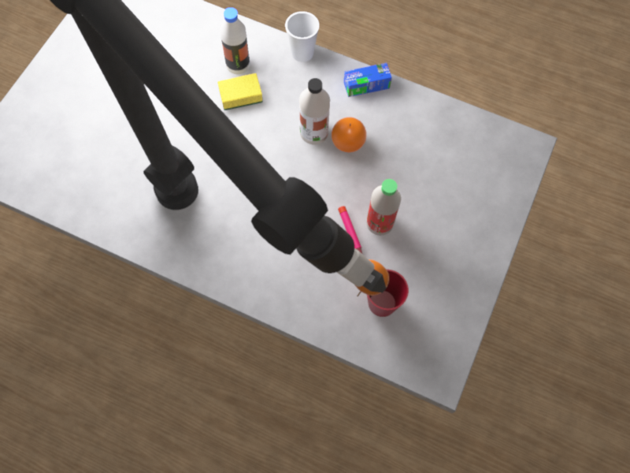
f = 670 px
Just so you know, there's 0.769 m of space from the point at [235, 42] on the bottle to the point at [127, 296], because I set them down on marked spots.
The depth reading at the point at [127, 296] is 1.616 m.
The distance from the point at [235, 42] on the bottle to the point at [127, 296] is 0.769 m.
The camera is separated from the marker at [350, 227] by 1.045 m.
